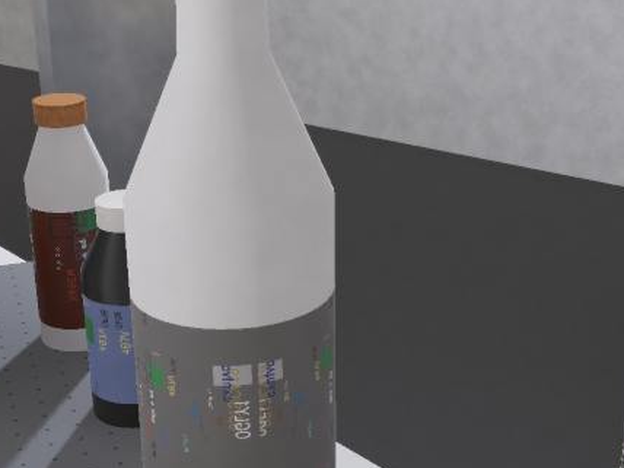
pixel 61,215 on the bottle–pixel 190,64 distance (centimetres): 31
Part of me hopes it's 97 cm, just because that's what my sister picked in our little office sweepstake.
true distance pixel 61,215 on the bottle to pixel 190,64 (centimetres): 31
